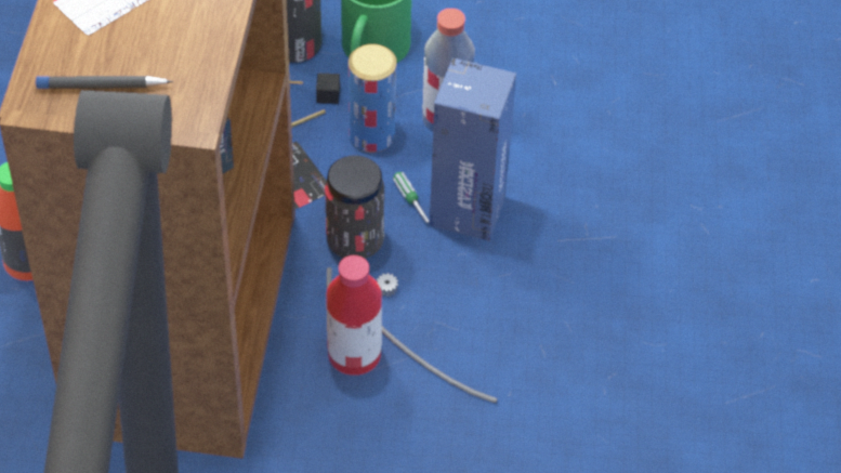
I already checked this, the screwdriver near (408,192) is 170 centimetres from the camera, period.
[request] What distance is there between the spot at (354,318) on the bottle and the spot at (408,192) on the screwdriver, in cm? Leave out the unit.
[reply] 19
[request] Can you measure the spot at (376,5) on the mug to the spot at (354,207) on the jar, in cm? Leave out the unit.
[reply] 22
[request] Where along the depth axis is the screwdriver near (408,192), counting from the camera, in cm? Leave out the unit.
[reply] 170
